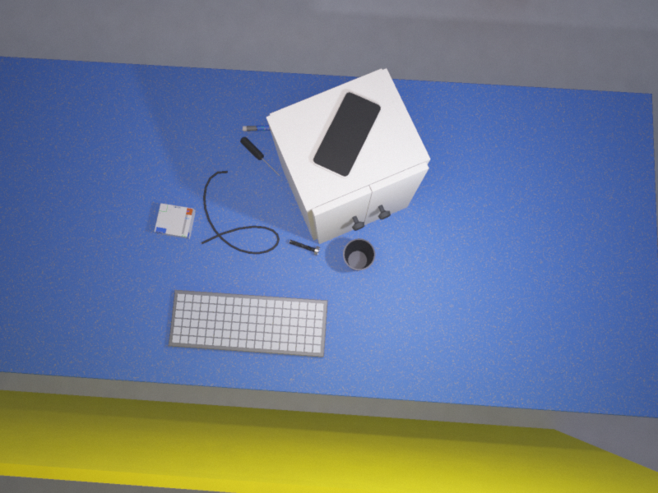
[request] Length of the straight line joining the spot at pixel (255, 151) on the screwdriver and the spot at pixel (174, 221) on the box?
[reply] 0.25 meters
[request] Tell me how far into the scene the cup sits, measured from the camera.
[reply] 1.27 meters or so.
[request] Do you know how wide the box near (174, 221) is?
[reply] About 0.08 meters.
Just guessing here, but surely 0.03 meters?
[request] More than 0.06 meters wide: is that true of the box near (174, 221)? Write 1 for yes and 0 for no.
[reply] 1
